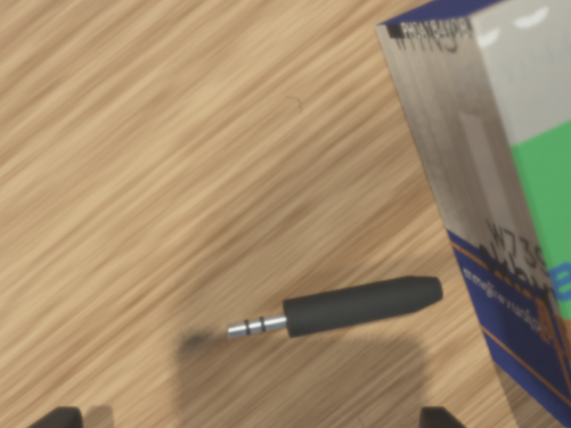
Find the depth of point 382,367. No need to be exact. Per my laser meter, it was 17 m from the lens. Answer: About 17 centimetres, going by the photo. Is 17 m a typo?
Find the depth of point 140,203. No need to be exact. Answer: 15 centimetres
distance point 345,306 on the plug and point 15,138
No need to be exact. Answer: 8 centimetres
